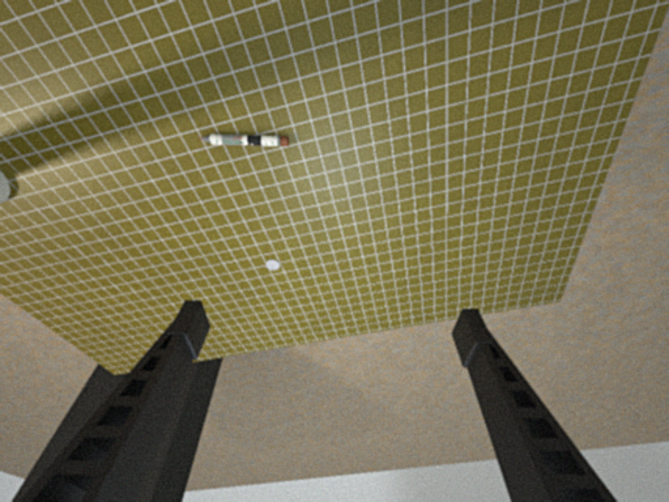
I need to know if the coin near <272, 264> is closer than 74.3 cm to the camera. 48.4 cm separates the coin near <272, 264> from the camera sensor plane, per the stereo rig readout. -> yes
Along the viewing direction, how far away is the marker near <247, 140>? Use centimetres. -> 34.9 cm
